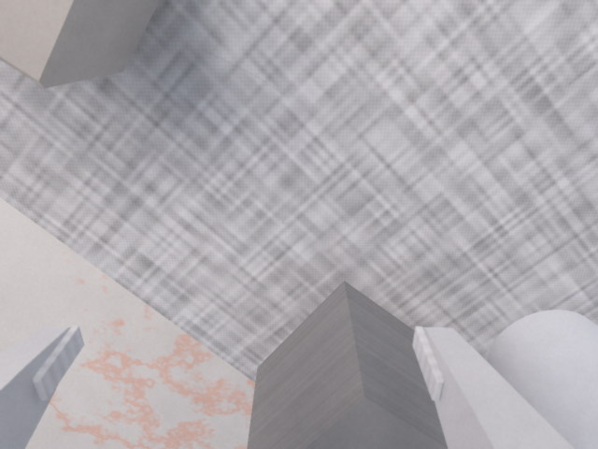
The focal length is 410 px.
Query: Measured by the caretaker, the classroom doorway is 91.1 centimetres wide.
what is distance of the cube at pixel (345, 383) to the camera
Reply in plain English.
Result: Relative to the camera, the cube at pixel (345, 383) sits at a depth of 12.4 centimetres.
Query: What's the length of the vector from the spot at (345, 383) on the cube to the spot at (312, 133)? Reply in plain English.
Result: The vector from the spot at (345, 383) on the cube to the spot at (312, 133) has a length of 8.2 centimetres.
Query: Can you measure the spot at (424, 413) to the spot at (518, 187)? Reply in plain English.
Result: A string stretched from the spot at (424, 413) to the spot at (518, 187) would measure 8.6 centimetres.
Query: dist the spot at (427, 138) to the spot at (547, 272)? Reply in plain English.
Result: The distance from the spot at (427, 138) to the spot at (547, 272) is 7.7 centimetres.
